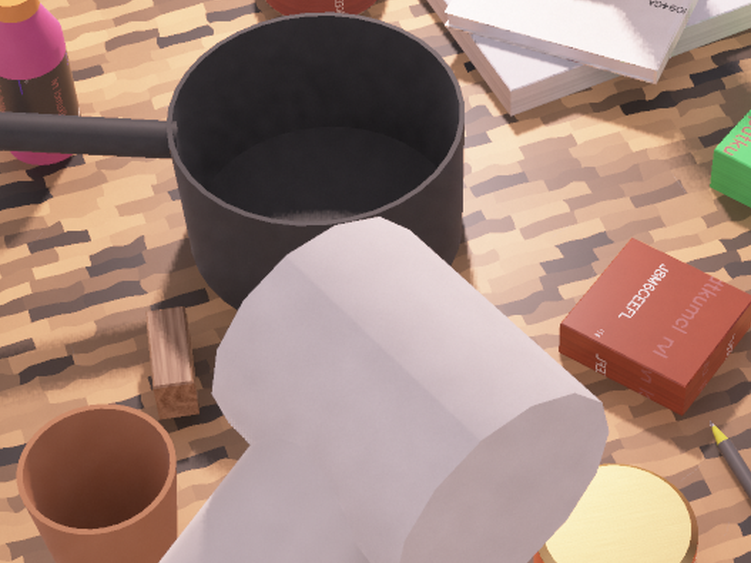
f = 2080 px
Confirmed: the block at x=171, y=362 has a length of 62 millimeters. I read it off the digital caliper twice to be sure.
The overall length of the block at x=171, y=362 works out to 62 millimeters.
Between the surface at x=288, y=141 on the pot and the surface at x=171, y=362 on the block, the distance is 205 millimeters.
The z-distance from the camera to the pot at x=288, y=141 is 1302 millimeters.
